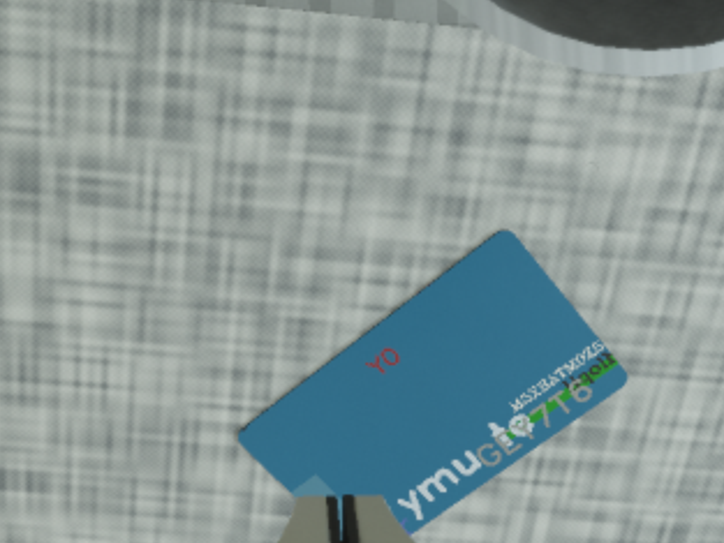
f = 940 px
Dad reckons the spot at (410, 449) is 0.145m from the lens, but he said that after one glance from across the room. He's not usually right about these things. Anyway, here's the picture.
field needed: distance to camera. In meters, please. That's 0.242m.
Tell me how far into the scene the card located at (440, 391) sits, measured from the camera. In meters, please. Around 0.236m.
